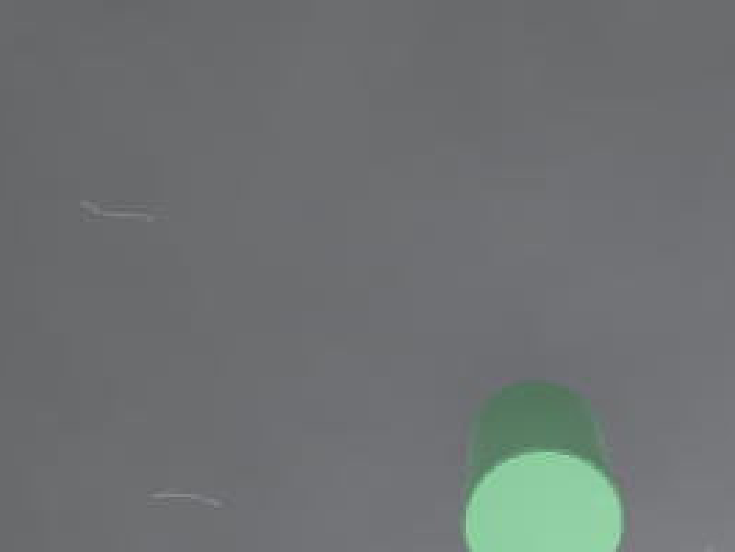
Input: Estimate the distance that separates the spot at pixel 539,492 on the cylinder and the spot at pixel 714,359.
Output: roughly 2.6 inches
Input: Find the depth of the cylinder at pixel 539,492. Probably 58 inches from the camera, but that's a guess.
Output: roughly 7.4 inches
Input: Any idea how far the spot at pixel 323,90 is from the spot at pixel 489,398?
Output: roughly 3.2 inches
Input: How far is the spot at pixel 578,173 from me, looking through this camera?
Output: roughly 8.7 inches
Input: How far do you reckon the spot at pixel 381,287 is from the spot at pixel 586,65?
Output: roughly 2.8 inches
